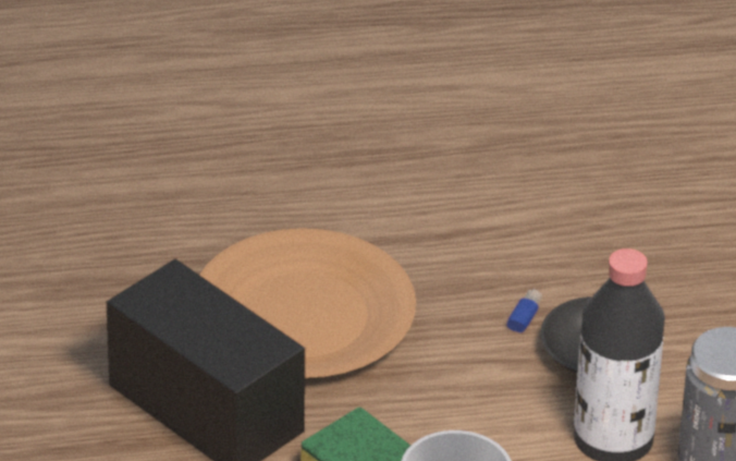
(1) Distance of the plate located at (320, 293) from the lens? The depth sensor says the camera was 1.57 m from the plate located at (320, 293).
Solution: 1.57 m.
